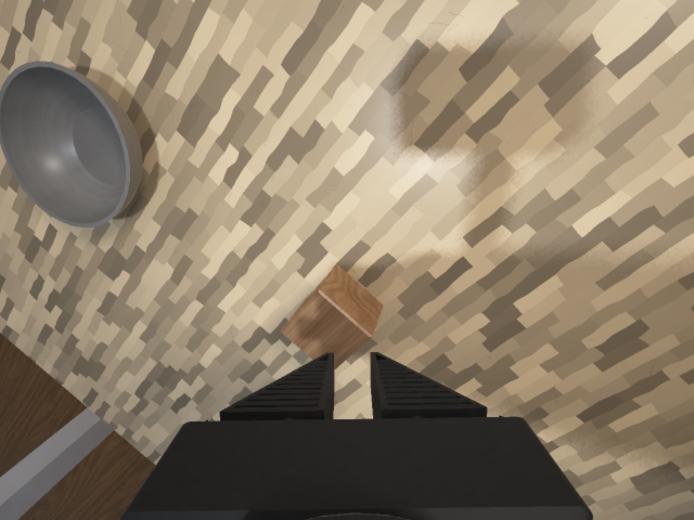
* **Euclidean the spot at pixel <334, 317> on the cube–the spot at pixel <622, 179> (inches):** 6.8
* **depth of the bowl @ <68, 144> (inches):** 10.5
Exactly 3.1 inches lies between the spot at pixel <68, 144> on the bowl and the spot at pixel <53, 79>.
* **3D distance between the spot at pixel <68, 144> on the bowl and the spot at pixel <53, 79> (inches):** 3.1
